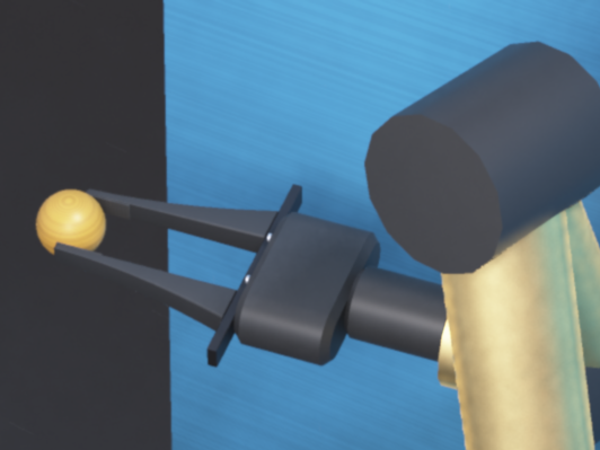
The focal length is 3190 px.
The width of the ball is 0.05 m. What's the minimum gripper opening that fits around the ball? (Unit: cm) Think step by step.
True size = 5.0 cm (from the question)
There's nothing to calculate: the width is 5.0 cm.
